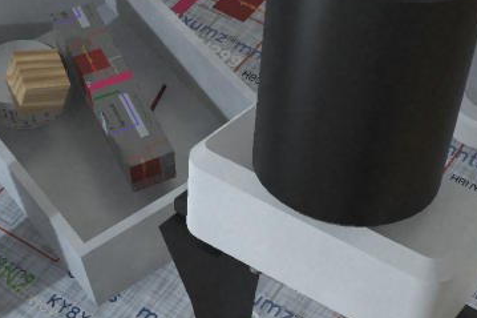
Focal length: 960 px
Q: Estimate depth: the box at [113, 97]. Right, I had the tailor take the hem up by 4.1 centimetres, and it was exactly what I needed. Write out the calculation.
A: Real size ≈ 4.5 cm
Opposite edges: (90, 107), (136, 83)
Size in pixels = √((136 - 90)² + (107 - 83)²) = 52 px
Distance = focal length × real size / size in pixels = 960 × 4.5 / 52 = 83.1 cm
